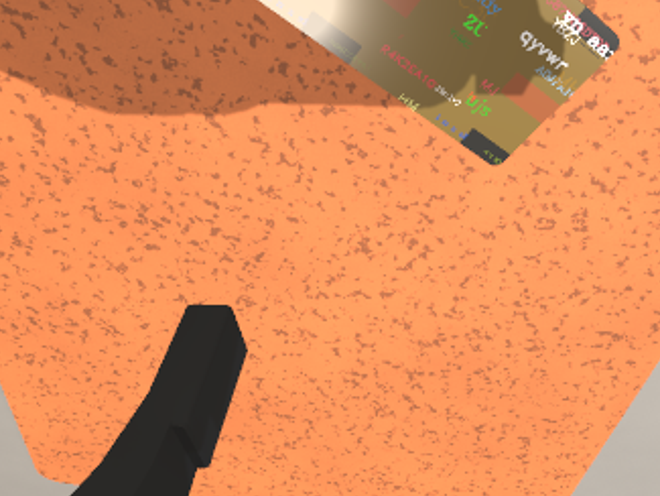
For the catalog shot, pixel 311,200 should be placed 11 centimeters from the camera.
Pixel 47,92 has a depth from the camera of 22 centimeters.
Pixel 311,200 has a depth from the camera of 22 centimeters.
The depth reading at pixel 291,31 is 18 centimeters.
